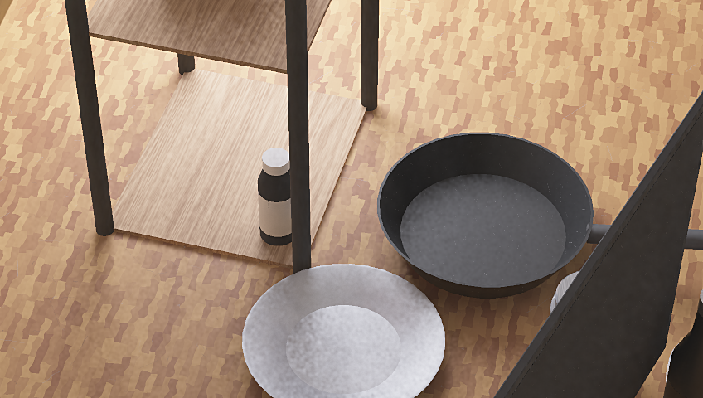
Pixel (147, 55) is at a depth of 2.3 m.
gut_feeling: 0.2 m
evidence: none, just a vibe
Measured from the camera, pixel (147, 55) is 2.3 m away.
